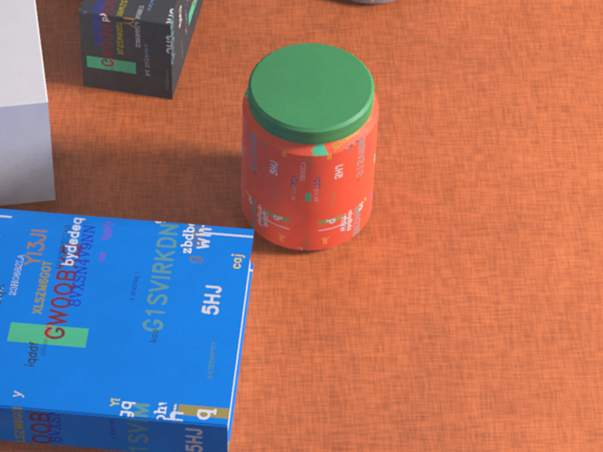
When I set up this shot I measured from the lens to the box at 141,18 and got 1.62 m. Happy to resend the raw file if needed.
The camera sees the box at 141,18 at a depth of 1.62 m.
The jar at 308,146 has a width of 0.09 m.
